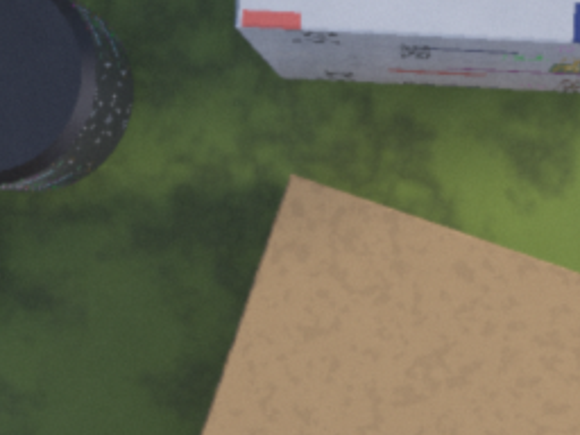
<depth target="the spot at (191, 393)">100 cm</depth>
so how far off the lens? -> 100 cm
